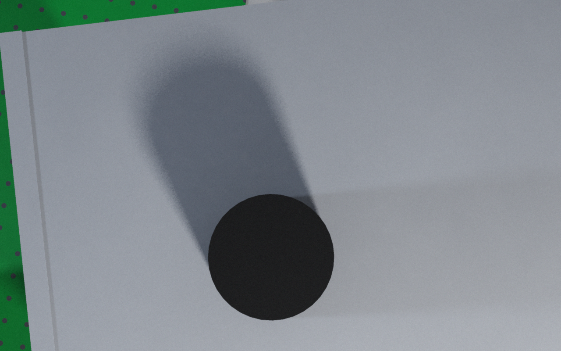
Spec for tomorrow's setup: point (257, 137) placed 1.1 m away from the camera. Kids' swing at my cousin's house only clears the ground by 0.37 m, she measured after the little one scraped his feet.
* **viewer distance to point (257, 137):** 0.51 m
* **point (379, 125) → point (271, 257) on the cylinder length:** 0.07 m
